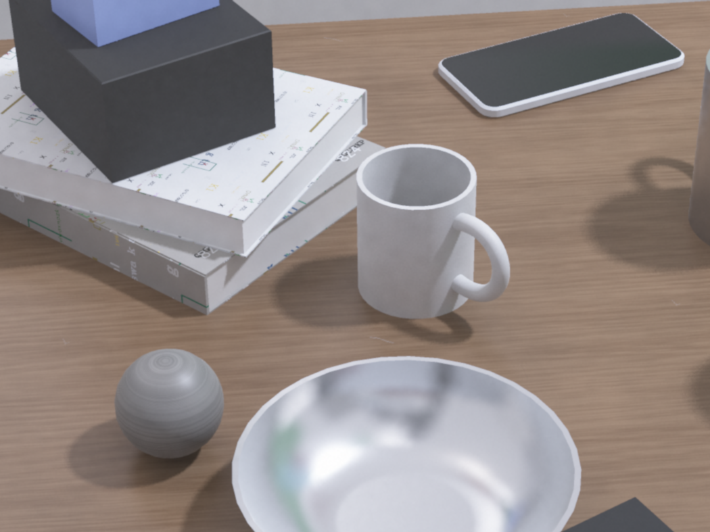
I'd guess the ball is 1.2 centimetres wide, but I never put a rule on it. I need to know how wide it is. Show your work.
Distance from the camera ≈ 93.4 cm
Endpoints: (131, 441), (208, 364)
Apparent size = √((208 - 131)² + (441 - 364)²) = 109 px
Focal length ≈ 1840 px
Real size = distance from the camera · apparent size / focal length = 93.4 · 109 / 1840 = 5.5 cm
